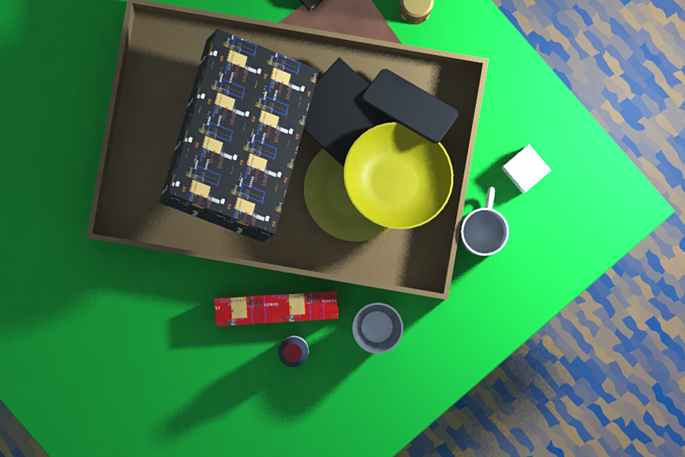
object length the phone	0.5 feet.
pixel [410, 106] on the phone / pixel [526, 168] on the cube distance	0.7 feet.
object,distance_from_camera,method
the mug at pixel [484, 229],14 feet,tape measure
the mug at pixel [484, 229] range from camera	14 feet.
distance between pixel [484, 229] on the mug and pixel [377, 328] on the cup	0.8 feet.
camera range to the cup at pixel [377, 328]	14 feet.
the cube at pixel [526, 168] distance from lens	13.8 feet.
